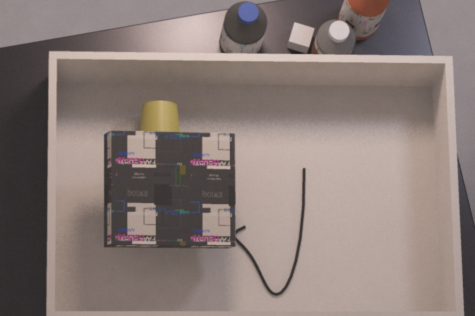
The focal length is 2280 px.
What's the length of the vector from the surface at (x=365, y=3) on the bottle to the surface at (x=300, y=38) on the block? 14 cm
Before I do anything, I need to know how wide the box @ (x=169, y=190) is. 19 cm
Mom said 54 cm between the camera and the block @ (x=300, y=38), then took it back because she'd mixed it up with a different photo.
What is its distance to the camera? 349 cm
